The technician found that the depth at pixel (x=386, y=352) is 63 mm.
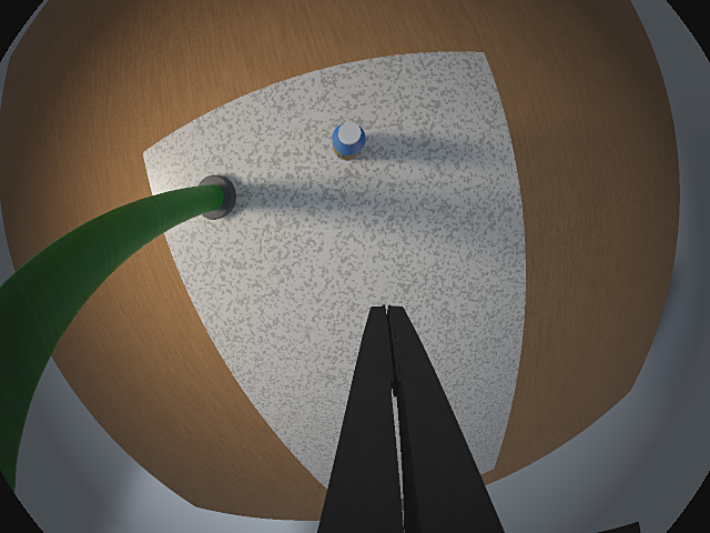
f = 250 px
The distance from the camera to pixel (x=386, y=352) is 63 mm.
